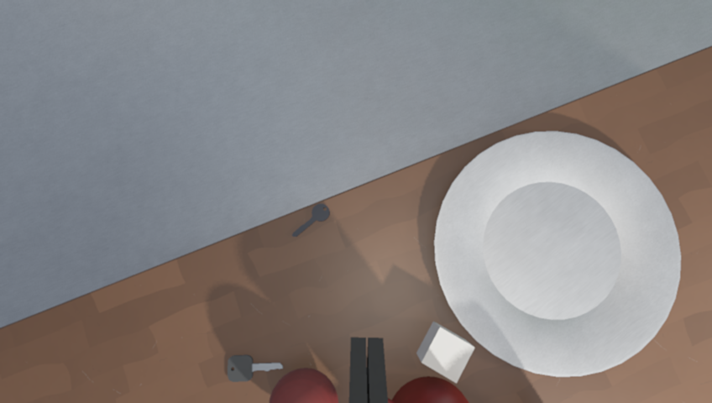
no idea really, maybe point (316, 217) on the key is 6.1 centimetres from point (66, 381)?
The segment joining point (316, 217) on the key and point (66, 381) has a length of 32.6 centimetres.
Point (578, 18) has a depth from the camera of 114.5 centimetres.
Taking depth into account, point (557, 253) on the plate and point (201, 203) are 91.8 centimetres apart.
